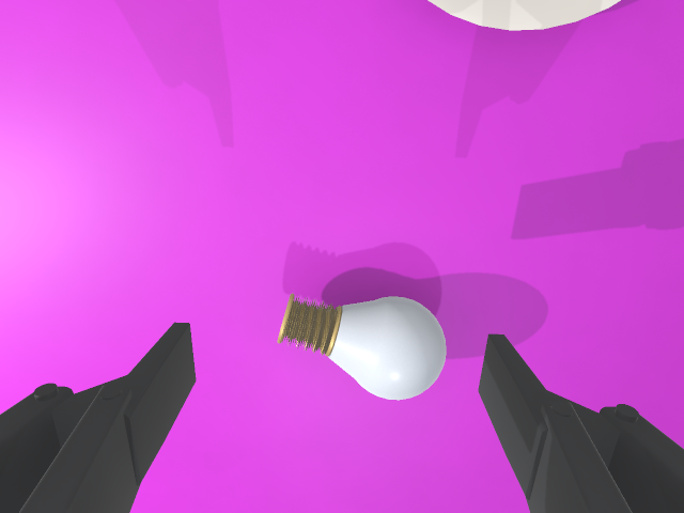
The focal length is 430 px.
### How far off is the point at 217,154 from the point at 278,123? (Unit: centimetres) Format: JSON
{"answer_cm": 3}

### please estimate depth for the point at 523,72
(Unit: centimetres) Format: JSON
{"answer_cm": 19}

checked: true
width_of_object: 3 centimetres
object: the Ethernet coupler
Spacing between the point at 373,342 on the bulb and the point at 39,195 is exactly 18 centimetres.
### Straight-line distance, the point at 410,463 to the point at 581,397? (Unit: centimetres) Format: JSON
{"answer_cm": 11}

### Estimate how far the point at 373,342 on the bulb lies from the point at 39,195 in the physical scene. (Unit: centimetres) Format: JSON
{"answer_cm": 18}

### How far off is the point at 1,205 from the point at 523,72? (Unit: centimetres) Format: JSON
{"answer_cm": 26}

